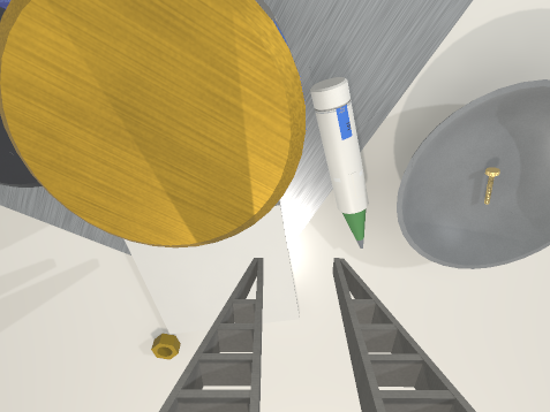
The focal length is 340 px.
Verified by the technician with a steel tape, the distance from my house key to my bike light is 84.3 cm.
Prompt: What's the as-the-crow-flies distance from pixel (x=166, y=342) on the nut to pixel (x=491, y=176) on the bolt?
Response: 26 cm

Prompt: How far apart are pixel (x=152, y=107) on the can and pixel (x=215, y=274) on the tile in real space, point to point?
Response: 18.2 cm

